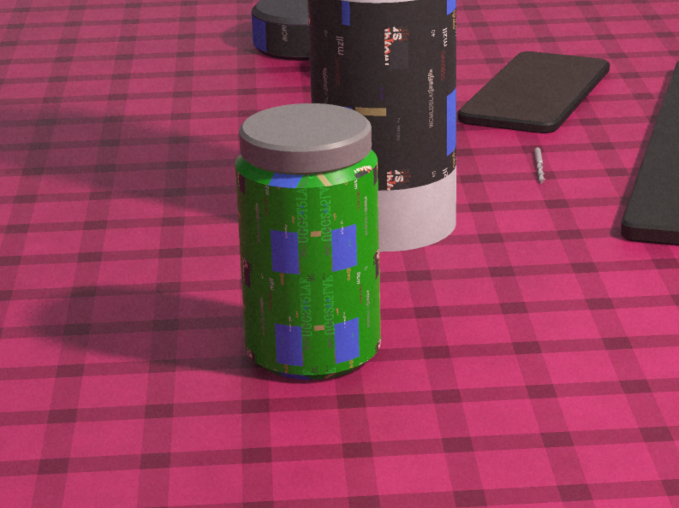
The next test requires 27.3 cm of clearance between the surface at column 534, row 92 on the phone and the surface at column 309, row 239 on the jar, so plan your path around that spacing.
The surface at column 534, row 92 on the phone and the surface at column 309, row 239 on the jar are 45.9 cm apart.
